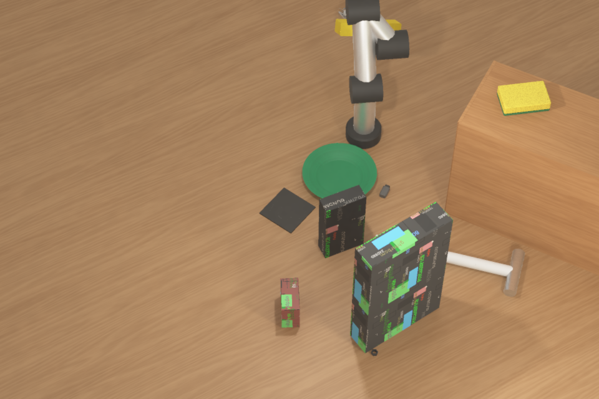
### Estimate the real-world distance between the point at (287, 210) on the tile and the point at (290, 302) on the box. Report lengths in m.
0.3 m

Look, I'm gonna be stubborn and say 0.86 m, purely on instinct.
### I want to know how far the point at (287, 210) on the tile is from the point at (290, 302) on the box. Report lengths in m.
0.3 m

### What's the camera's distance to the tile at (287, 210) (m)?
2.95 m

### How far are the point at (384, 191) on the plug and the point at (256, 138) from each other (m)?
0.34 m

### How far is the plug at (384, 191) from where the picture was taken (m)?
2.97 m

